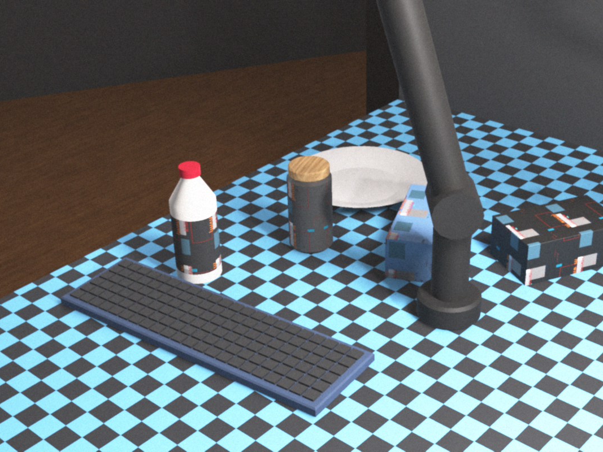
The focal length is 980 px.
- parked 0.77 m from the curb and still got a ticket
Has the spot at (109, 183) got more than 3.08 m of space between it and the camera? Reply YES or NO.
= YES
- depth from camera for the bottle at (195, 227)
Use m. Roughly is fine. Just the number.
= 1.36
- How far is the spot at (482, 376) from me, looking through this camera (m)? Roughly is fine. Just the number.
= 1.2
